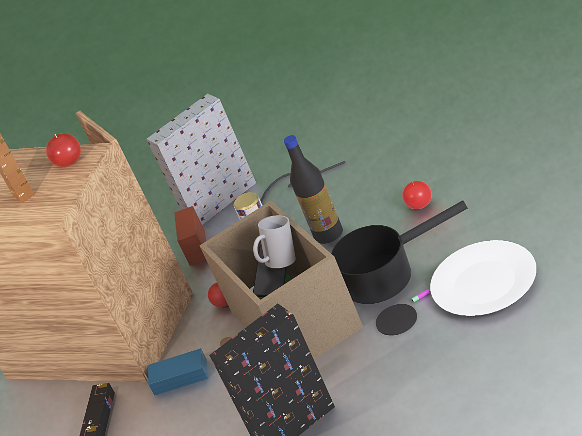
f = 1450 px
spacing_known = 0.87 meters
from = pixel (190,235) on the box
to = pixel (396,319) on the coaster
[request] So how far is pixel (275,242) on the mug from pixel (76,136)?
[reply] 1.75 meters
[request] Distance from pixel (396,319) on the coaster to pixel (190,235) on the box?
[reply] 0.87 meters
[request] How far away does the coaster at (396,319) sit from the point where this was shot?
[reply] 4.48 meters
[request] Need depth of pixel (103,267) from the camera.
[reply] 4.44 meters
